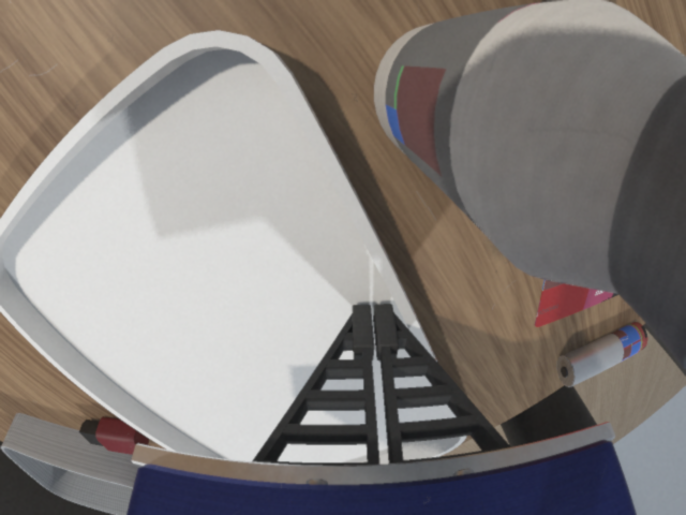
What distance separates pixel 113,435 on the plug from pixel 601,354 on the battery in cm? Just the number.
29.8
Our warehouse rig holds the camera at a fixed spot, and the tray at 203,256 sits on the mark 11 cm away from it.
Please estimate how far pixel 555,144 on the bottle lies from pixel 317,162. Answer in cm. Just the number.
7.7
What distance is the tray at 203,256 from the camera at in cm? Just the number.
11
